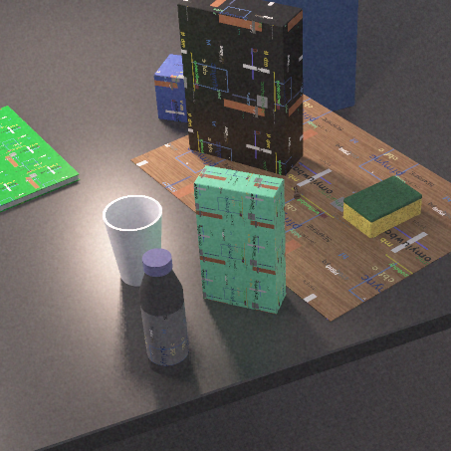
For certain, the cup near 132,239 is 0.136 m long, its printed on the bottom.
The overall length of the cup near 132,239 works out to 0.136 m.
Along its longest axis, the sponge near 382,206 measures 0.12 m.
